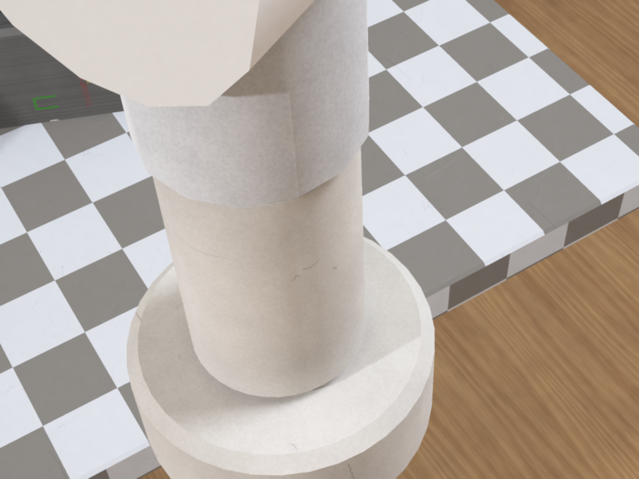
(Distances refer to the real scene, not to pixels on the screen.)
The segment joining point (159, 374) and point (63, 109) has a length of 0.447 m.
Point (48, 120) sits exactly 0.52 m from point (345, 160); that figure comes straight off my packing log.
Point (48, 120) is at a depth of 0.715 m.
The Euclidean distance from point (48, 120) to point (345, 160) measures 0.52 m.
